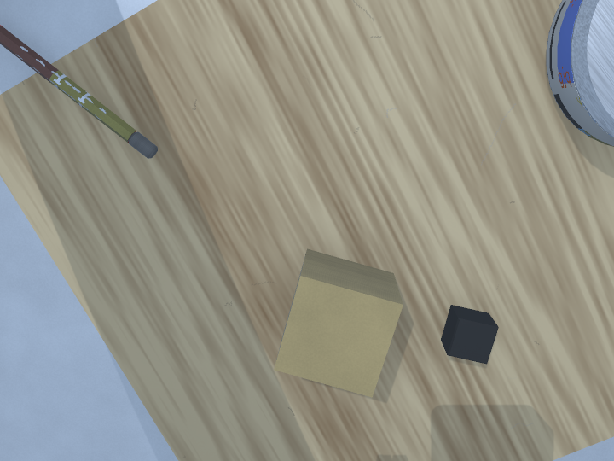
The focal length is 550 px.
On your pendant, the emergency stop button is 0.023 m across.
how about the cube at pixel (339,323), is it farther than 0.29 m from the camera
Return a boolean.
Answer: false
